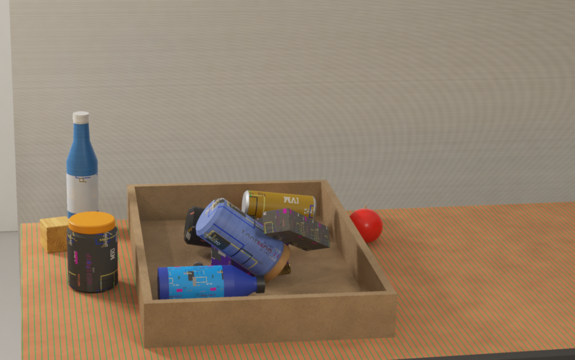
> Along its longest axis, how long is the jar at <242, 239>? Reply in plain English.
The true length of the jar at <242, 239>, not its pixel size, is 0.5 feet.
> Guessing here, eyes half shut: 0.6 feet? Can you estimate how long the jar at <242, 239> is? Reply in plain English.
The longest visible dimension of the jar at <242, 239> is 0.5 feet.
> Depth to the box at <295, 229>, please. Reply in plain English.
The box at <295, 229> is at a depth of 7 feet.
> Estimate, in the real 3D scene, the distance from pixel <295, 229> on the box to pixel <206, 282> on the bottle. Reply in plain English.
Straight-line distance, pixel <295, 229> on the box to pixel <206, 282> on the bottle: 0.6 feet.
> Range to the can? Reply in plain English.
Measured from the camera, the can is 8 feet away.
